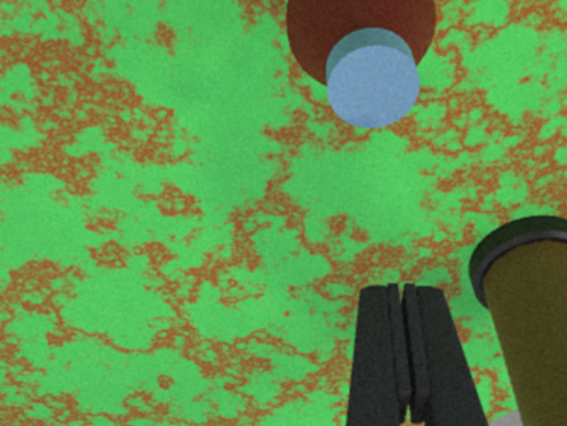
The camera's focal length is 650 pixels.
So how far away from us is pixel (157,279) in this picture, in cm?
49.3 cm
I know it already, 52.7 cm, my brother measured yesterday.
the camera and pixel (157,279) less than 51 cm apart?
nope
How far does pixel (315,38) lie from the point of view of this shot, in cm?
24.5 cm
